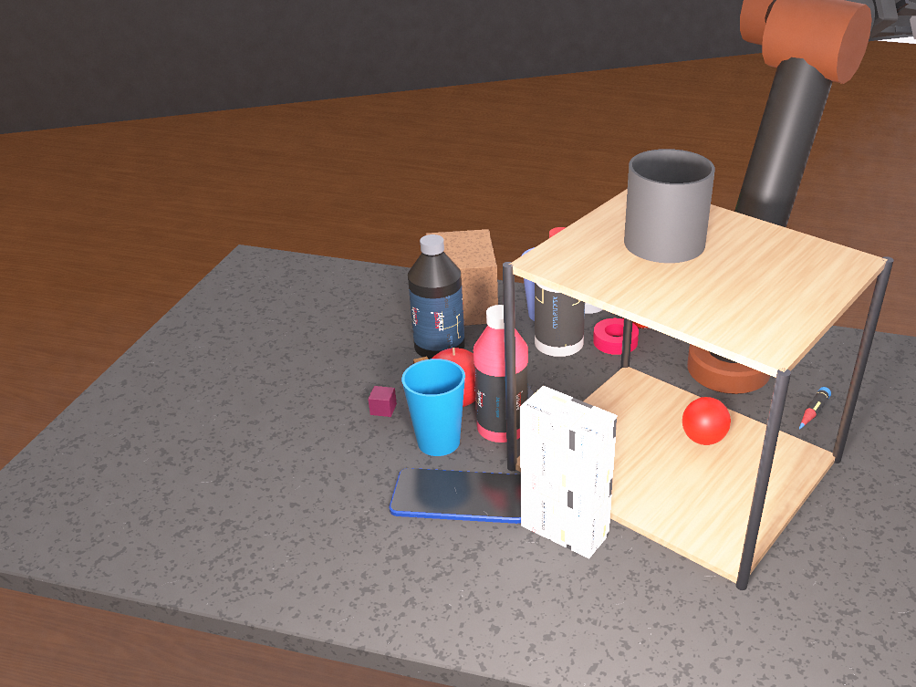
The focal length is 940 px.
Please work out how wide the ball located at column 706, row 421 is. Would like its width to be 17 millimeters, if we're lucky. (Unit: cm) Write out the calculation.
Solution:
Depth ≈ 109.0 cm
Opposite edges: (685, 431), (727, 410)
Size in pixels = √((727 - 685)² + (431 - 410)²) = 47 px
Physical size = depth · size in pixels / focal length = 109.0 · 47 / 940 = 5.5 cm
